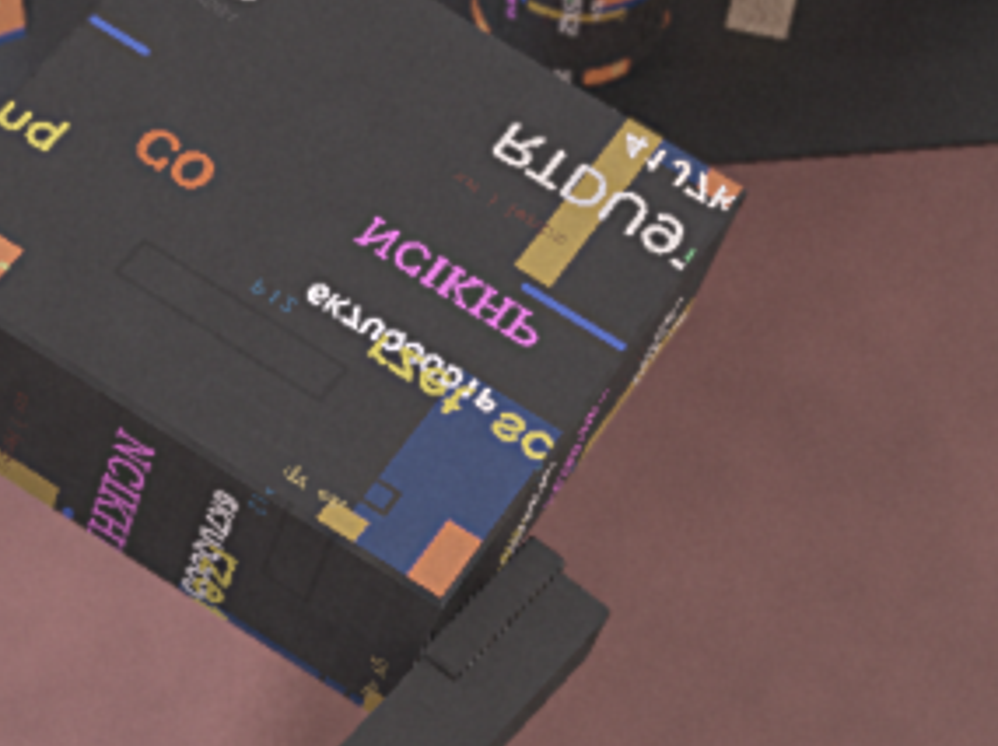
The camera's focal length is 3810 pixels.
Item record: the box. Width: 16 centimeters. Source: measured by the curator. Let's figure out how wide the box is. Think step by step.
Real span = 16.0 cm (your figure)
Answer: 16.0 cm
